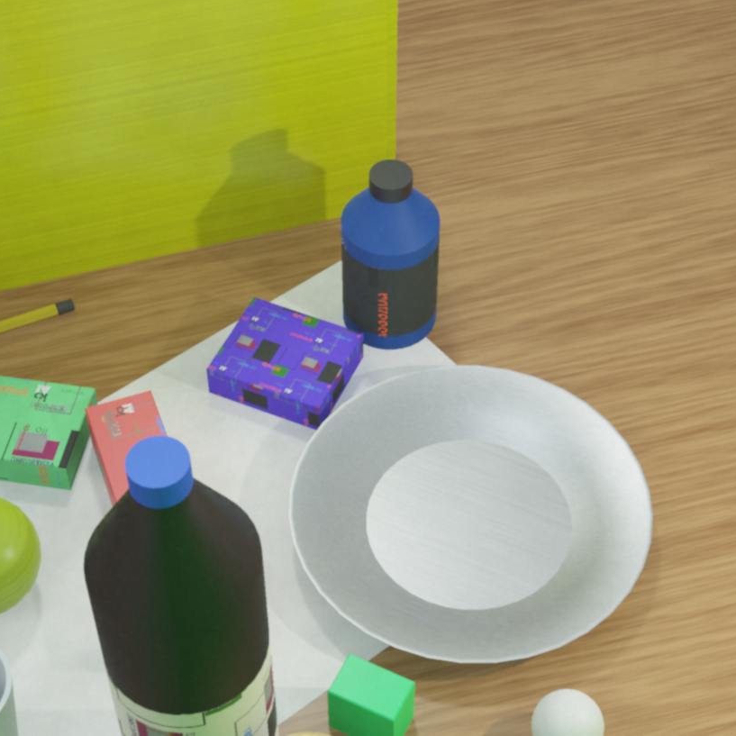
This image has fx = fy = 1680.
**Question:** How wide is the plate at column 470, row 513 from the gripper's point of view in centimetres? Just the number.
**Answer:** 23.7

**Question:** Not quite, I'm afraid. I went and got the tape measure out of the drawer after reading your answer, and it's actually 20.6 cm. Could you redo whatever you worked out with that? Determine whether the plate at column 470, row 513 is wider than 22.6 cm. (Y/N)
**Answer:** N.

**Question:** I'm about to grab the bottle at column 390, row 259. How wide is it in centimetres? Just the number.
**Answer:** 5.8

